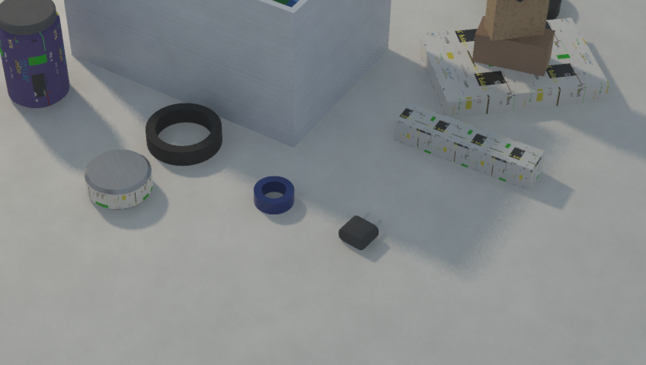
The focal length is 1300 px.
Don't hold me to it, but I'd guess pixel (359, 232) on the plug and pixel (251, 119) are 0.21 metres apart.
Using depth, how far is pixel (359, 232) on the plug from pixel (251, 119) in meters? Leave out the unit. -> 0.26
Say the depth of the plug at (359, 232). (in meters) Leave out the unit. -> 1.6
